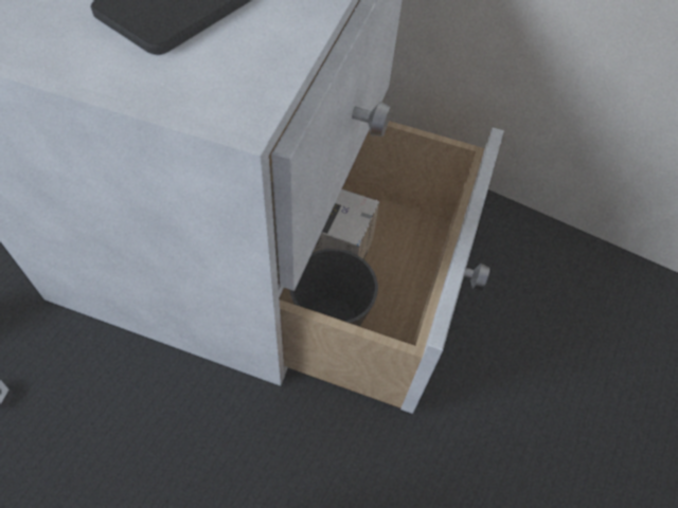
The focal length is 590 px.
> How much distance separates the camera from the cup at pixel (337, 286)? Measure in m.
0.639 meters
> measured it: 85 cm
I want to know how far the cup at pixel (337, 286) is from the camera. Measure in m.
0.85 meters
